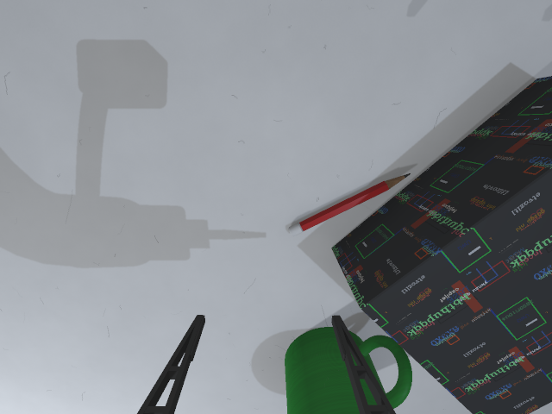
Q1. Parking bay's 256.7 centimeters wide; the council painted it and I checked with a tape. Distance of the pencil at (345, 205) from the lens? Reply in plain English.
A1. The depth is 20.5 centimeters.

